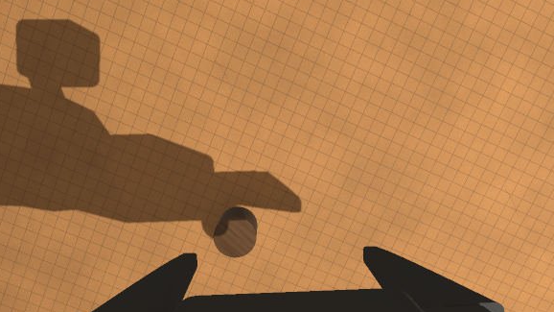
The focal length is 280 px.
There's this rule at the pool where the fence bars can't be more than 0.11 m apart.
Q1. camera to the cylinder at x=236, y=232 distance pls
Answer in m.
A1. Approximately 0.184 m.

